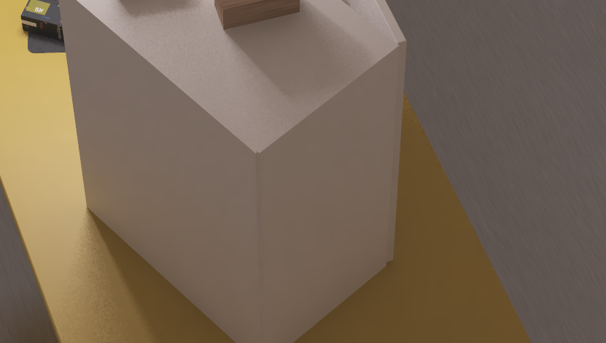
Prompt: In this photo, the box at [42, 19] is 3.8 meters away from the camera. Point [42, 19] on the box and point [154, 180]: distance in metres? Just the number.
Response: 0.58

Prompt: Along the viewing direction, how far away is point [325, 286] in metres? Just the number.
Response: 3.44

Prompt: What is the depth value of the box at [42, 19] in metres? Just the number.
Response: 3.8

